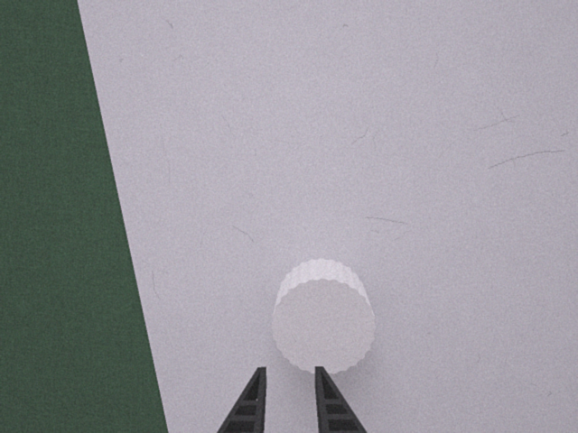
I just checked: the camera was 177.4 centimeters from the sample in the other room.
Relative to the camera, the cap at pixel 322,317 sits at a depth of 17.2 centimeters.
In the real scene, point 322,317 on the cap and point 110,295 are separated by 12.3 centimeters, point to point.
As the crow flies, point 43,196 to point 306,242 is 14.4 centimeters.
